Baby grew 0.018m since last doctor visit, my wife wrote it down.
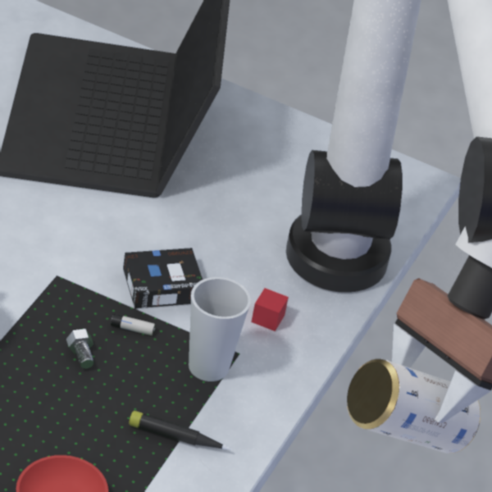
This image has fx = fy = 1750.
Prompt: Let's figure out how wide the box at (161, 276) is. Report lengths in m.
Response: Roughly 0.09m.

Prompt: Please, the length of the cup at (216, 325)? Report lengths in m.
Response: Roughly 0.12m.

